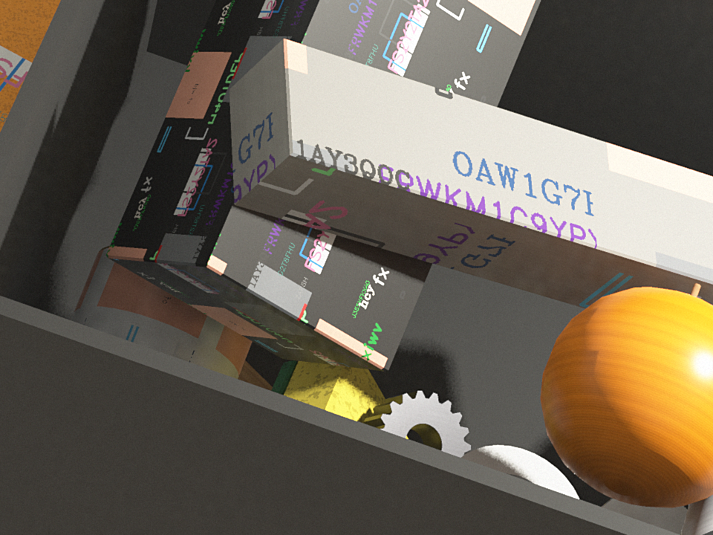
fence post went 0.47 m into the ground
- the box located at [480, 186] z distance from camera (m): 1.4
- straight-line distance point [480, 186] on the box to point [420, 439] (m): 0.2
